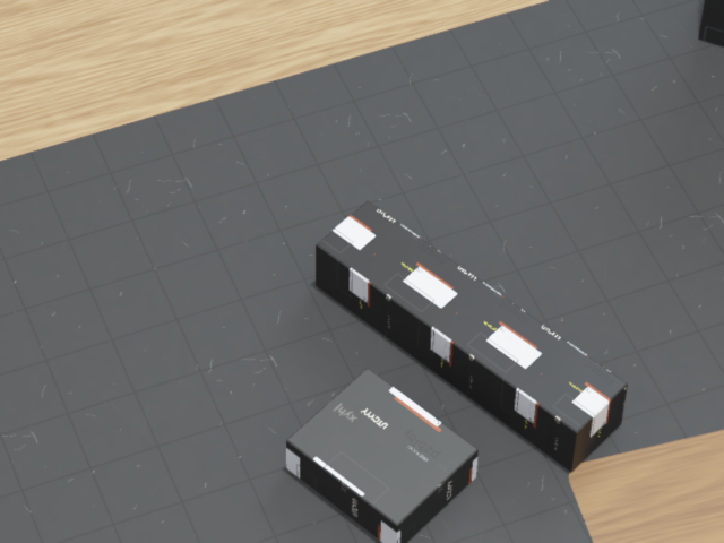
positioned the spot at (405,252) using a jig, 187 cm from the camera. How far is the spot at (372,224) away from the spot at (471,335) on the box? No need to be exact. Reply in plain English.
From the spot at (471,335) on the box to the spot at (372,224) it is 12 cm.

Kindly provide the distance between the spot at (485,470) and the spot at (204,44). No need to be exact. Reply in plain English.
The straight-line distance between the spot at (485,470) and the spot at (204,44) is 145 cm.

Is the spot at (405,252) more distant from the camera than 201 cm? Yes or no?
No.

